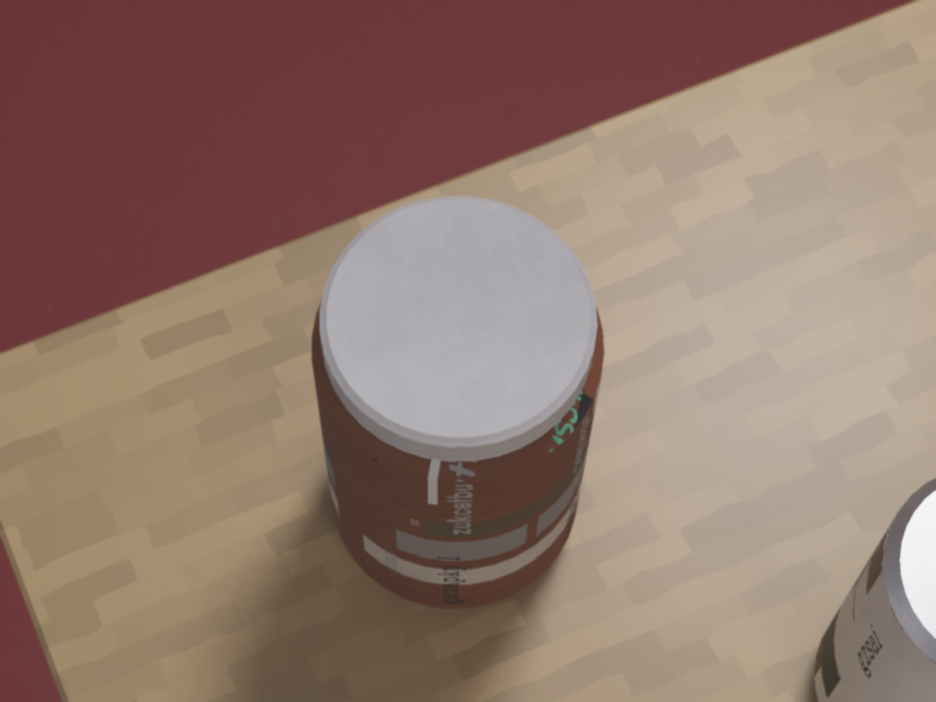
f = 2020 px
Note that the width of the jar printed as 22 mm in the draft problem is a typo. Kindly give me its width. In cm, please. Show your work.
Distance from the camera ≈ 58.2 cm
Endpoints: (314, 376), (591, 426)
Size in pixels = √((591 - 314)² + (426 - 376)²) = 281 px
Real size = distance from the camera · size in pixels / focal length = 58.2 · 281 / 2020 = 8.1 cm
